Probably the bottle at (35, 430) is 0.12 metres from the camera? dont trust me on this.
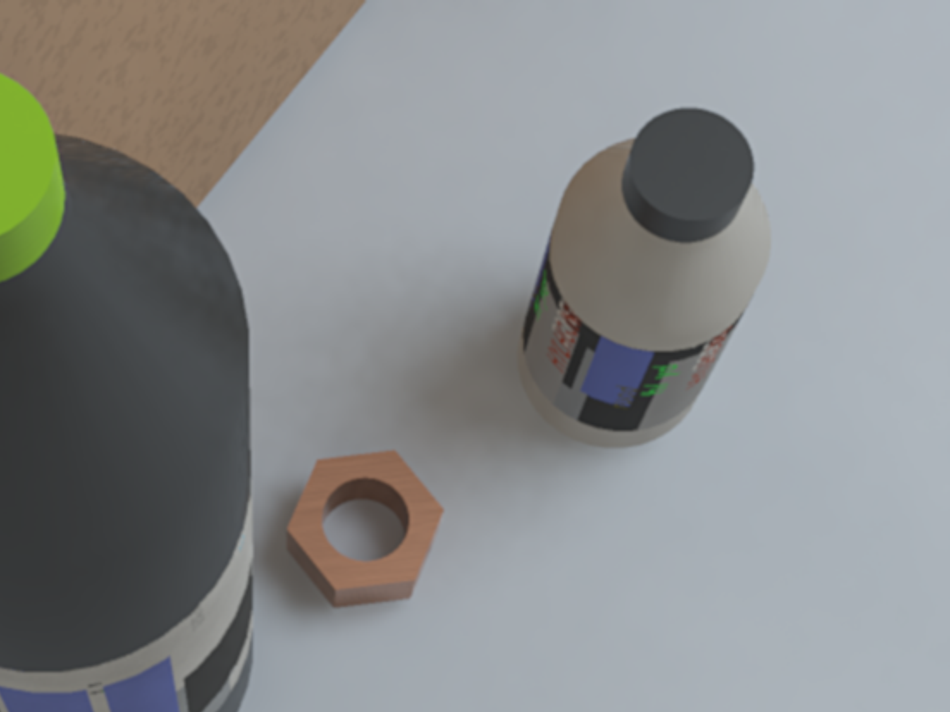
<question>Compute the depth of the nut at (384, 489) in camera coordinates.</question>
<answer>approx. 0.634 metres</answer>
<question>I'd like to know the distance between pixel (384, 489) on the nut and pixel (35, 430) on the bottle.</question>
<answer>approx. 0.268 metres</answer>
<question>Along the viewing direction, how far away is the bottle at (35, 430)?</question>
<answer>approx. 0.377 metres</answer>
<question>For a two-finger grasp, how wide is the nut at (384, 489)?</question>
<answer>approx. 0.039 metres</answer>
